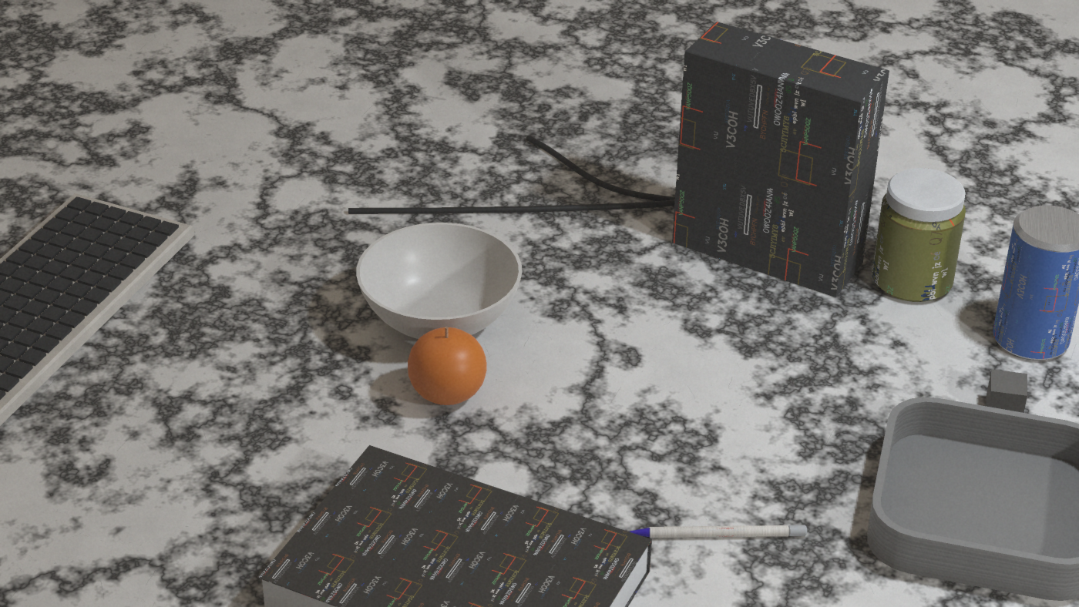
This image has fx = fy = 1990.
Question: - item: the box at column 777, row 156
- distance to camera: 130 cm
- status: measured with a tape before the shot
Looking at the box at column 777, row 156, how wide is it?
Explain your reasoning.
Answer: Distance: about 130.0 cm (given)
Edges: (678, 146), (875, 173)
Span in the image = sqrt((875 - 678)^2 + (173 - 146)^2) = 199 px
Physical span = distance * span in the image / focal length = 130.0 * 199 / 1990 = 13.0 cm
